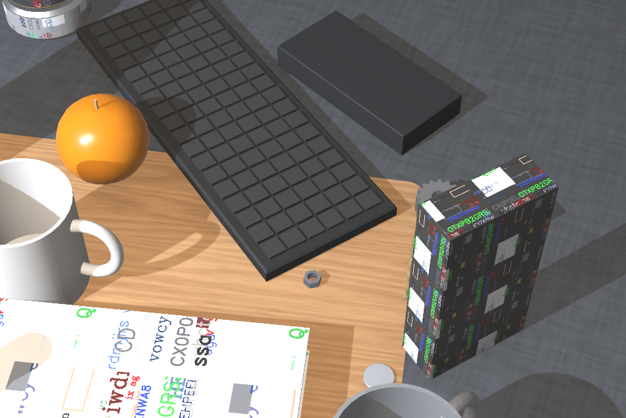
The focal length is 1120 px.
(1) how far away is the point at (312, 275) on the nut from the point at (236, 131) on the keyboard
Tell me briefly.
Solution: ~6 inches
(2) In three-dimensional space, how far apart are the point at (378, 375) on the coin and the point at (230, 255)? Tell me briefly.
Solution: Estimated: 7 inches.
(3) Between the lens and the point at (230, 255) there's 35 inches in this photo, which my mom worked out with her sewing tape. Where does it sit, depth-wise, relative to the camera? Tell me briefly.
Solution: Using the given value, 35 inches.
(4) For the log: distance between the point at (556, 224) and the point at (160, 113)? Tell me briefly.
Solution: I get 14 inches.
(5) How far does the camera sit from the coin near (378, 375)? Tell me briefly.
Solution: That's 32 inches.
